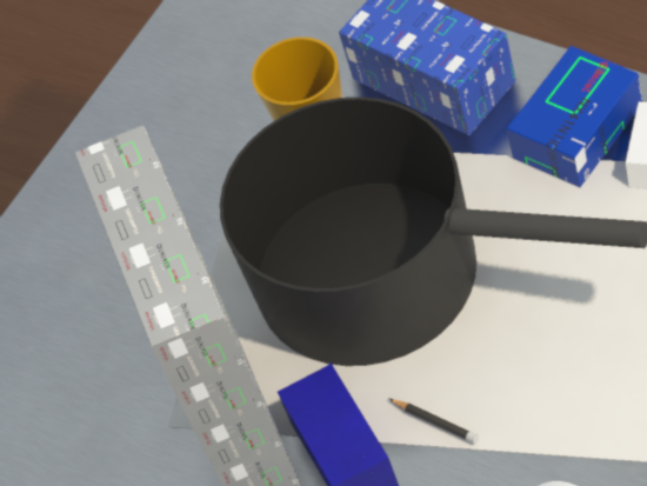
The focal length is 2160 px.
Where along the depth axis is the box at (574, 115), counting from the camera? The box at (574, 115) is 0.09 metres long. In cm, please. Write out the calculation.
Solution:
Real size = 9.0 cm (as stated)
Edge pixels: (536, 167), (613, 63)
Size in the image = sqrt((613 - 536)**2 + (167 - 63)**2) = 129 px
Depth = focal length * real size / size in the image = 2160 * 9.0 / 129 = 150.7 cm
